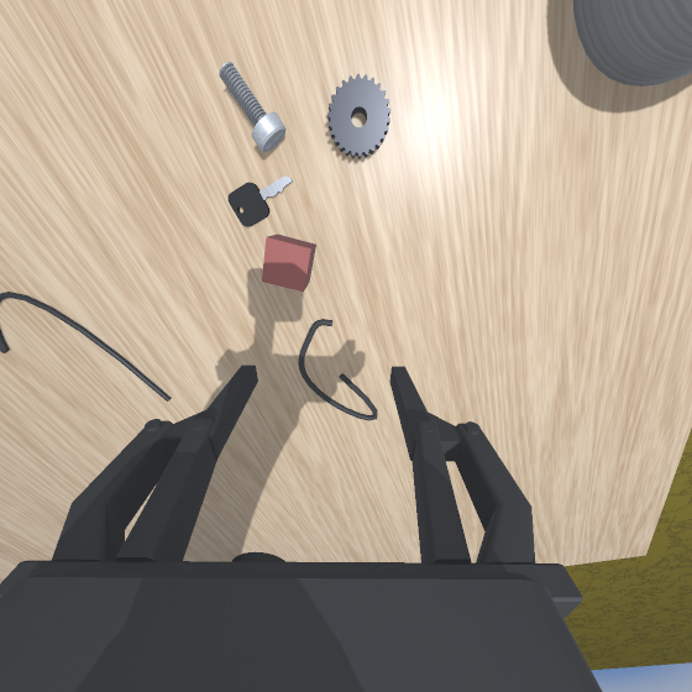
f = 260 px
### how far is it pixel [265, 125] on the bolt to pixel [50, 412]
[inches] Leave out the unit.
13.4

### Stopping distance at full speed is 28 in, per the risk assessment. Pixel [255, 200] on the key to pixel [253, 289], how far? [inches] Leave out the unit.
2.4

